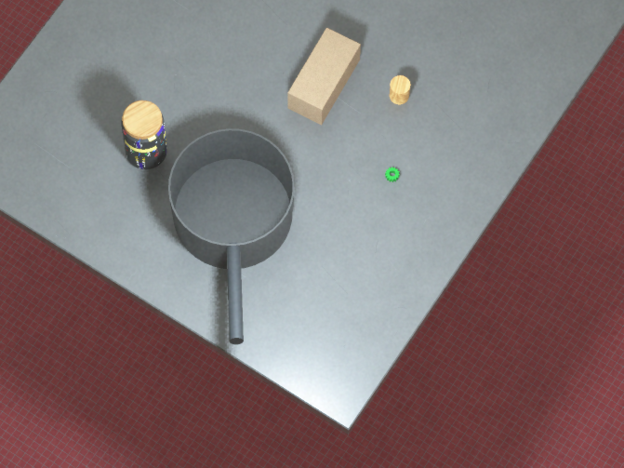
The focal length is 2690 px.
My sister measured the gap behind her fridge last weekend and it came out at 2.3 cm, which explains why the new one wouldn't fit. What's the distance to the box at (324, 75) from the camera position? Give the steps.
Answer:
Actual size ≈ 14.6 cm
Edges: (301, 114), (346, 37)
Size in pixels = √((346 − 301)² + (114 − 37)²) = 89 px
Depth = focal length × actual size ÷ size in pixels = 2690 × 14.6 ÷ 89 = 441.3 cm
